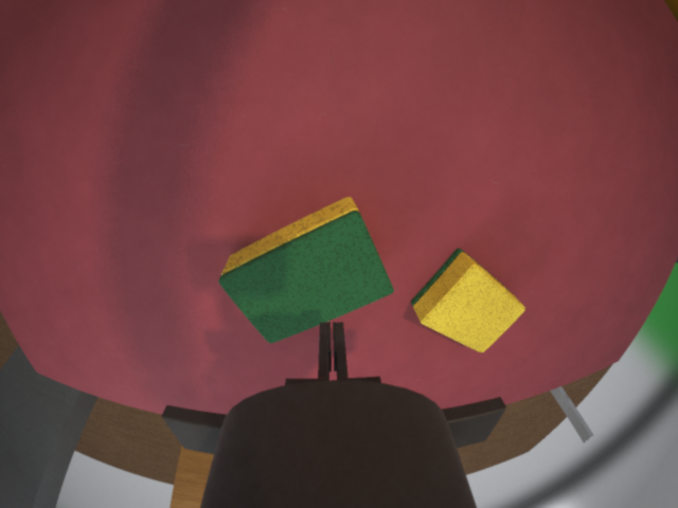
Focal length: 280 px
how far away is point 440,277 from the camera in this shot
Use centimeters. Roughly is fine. In camera coordinates, point 440,277 has a depth of 20 cm.
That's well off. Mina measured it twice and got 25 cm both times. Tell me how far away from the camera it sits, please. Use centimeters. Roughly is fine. The z-distance from the camera to point 440,277 is 25 cm.
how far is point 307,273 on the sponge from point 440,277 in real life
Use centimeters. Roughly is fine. A straight line from point 307,273 on the sponge to point 440,277 would be 13 cm long.
